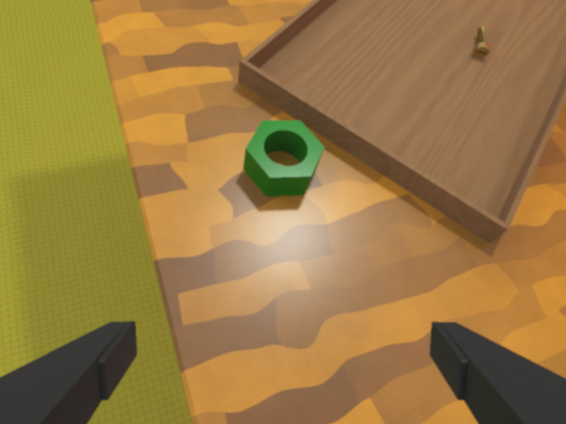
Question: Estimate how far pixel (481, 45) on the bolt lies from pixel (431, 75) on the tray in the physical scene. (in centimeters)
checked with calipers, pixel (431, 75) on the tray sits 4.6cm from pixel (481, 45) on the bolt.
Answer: Going straight from pixel (431, 75) on the tray to pixel (481, 45) on the bolt covers 4.6cm.

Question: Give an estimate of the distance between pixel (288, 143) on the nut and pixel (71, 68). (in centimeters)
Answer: The vector from pixel (288, 143) on the nut to pixel (71, 68) has a length of 107.2cm.

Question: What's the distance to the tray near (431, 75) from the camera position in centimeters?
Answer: The z-distance from the camera to the tray near (431, 75) is 29.4cm.

